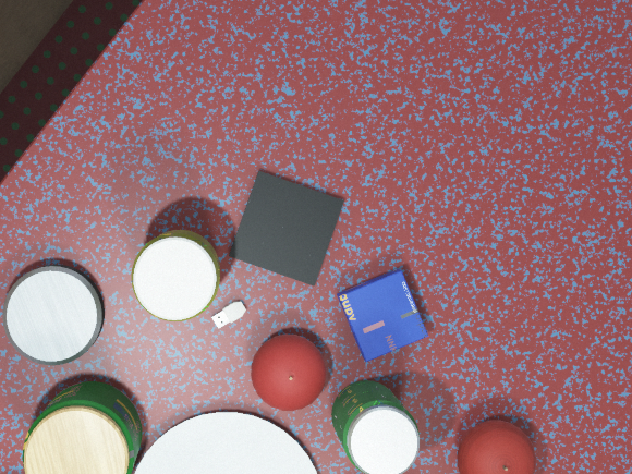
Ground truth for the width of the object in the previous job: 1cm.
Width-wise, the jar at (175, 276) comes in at 7cm.
